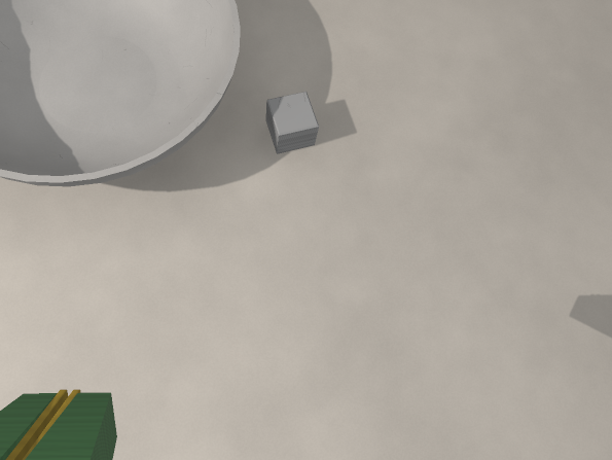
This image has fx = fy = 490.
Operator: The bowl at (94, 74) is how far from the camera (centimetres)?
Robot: Roughly 26 centimeters.
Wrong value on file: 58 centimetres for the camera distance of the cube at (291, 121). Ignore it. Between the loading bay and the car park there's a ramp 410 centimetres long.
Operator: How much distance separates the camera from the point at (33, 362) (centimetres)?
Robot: Roughly 21.6 centimeters.
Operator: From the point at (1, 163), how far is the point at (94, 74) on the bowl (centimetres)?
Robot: Roughly 7.3 centimeters.
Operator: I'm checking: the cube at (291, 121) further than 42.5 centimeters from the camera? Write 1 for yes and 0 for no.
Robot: 0
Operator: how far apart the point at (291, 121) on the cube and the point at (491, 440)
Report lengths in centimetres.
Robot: Roughly 17.8 centimeters.
